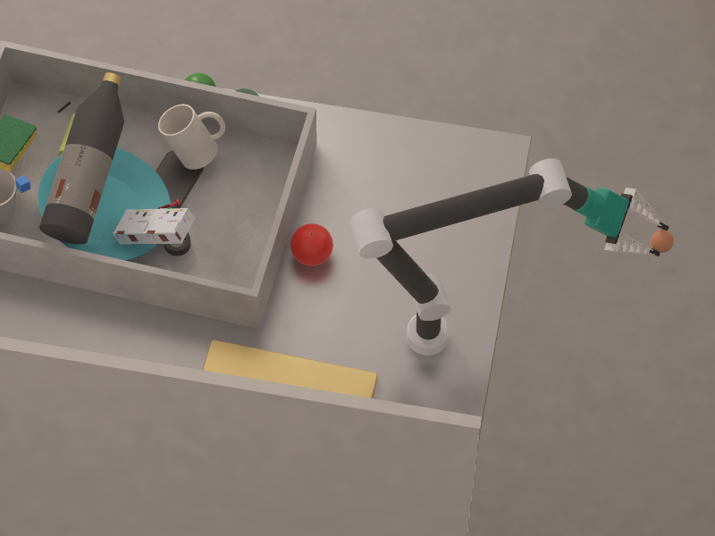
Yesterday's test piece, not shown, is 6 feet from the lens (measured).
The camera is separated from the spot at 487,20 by 18 feet.
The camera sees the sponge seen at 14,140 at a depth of 14 feet.
